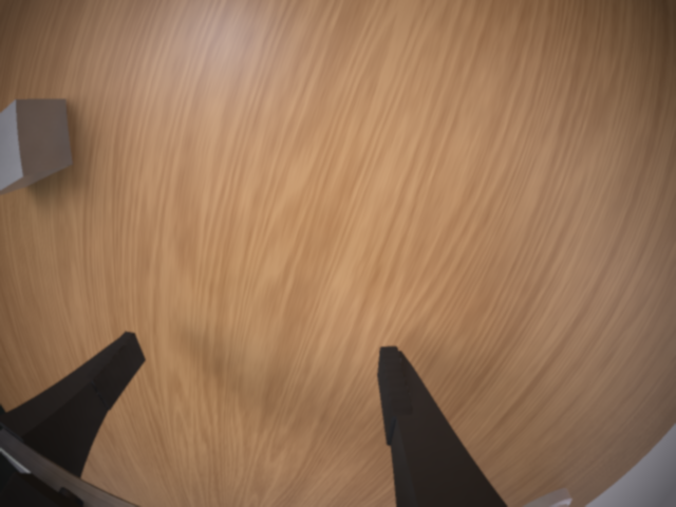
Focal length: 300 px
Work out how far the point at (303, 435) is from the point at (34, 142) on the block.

0.173 m

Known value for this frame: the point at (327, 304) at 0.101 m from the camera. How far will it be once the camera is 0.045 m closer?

0.056 m

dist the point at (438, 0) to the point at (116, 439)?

0.308 m

